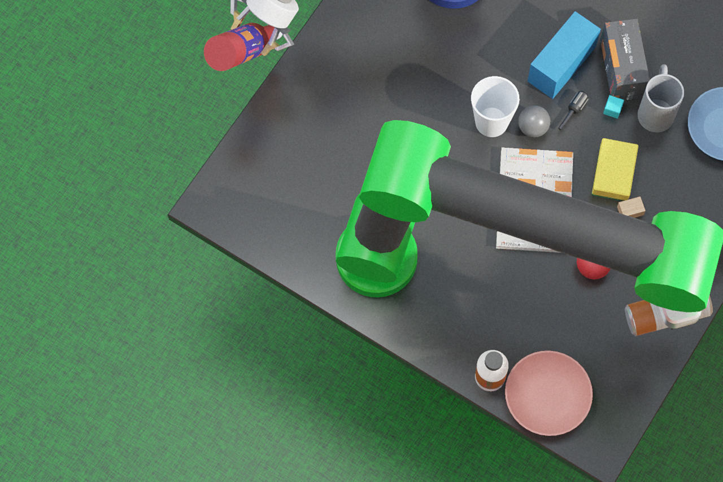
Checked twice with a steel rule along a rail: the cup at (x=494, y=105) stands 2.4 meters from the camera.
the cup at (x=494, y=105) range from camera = 2.4 meters
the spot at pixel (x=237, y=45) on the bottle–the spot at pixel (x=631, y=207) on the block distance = 0.6 meters
